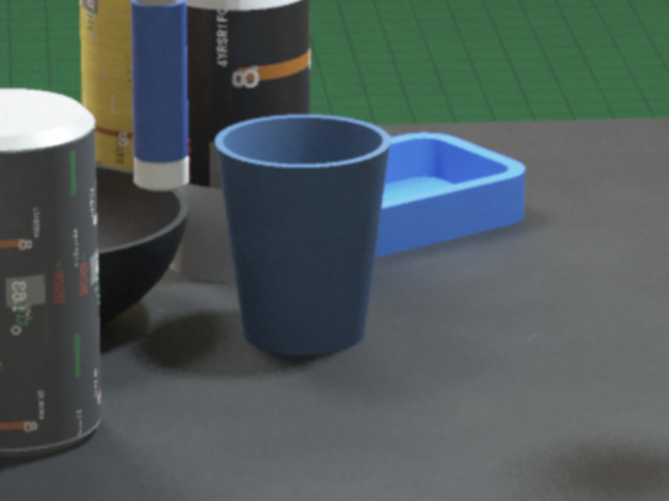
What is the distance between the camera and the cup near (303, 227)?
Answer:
Maybe 1.57 m.
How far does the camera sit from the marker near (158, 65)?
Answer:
1.36 m from the camera.
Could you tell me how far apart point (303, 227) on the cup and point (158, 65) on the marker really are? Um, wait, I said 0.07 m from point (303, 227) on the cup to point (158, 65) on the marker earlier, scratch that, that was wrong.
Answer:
Estimated: 0.22 m.
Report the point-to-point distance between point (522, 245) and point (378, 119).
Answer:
I get 2.51 m.
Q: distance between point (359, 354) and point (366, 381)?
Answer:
Close to 0.03 m.
